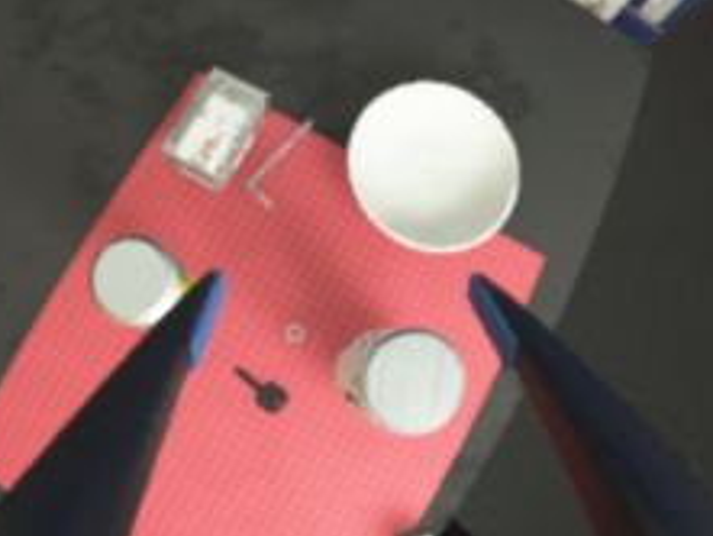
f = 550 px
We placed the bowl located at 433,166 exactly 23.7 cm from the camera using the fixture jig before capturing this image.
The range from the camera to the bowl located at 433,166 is 23.7 cm.
